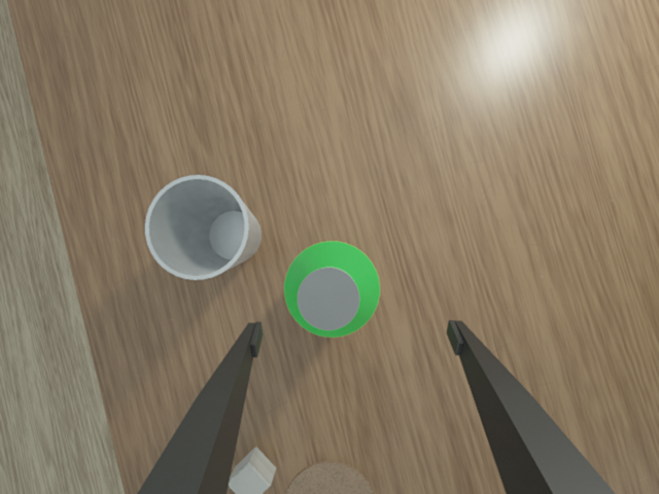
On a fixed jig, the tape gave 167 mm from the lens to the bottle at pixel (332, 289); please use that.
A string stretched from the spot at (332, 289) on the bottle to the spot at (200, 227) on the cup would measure 213 mm.
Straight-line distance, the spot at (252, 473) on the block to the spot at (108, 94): 404 mm.
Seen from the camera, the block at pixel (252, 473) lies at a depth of 318 mm.
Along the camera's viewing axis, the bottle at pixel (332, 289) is 167 mm out.
